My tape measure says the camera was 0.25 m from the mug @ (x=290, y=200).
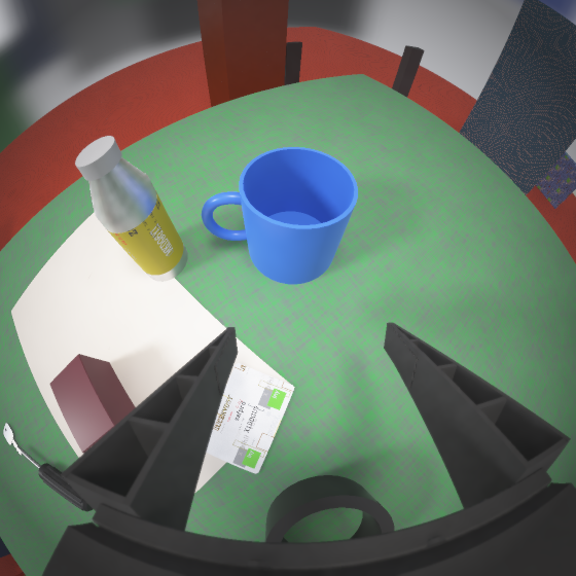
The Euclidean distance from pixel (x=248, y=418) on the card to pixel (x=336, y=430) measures 0.07 m.
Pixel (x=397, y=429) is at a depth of 0.19 m.
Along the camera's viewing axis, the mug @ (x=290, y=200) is 0.25 m out.
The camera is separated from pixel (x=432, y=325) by 0.23 m.
